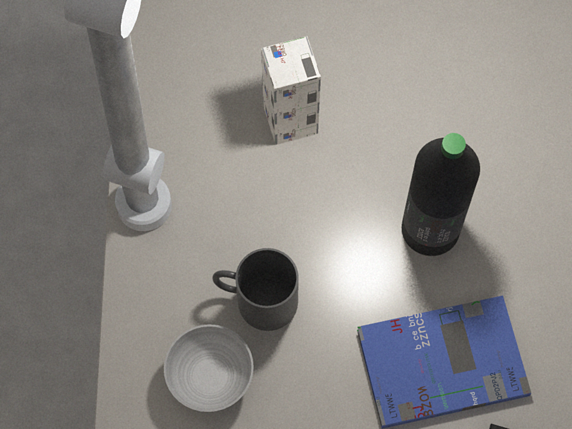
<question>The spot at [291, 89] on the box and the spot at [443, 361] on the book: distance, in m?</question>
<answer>Somewhere around 0.45 metres.</answer>
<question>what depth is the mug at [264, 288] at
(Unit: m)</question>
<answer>The camera is 2.03 metres from the mug at [264, 288].</answer>
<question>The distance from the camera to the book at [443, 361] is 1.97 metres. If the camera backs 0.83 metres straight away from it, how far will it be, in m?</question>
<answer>That would be 2.8 metres.</answer>
